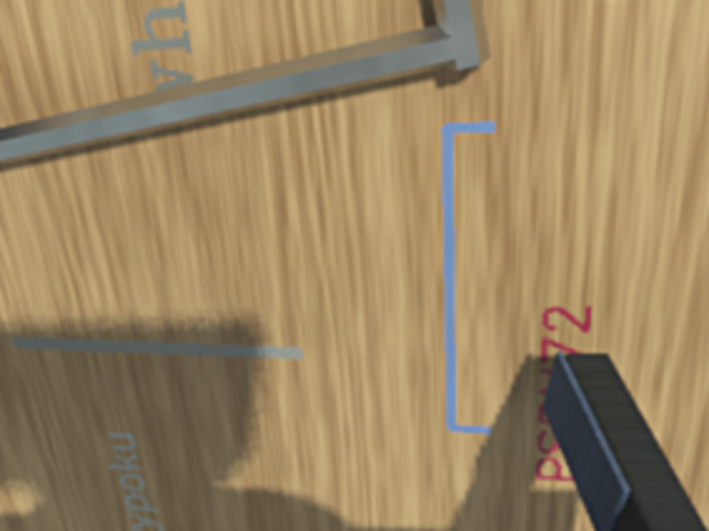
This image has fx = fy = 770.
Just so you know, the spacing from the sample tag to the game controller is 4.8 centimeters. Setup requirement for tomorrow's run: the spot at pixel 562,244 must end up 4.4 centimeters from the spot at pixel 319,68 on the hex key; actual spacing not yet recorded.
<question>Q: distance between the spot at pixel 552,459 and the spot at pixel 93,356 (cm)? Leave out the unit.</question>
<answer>9.1</answer>
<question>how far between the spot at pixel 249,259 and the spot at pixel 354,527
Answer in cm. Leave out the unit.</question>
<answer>6.6</answer>
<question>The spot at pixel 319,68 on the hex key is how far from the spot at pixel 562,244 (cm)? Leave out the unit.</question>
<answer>5</answer>
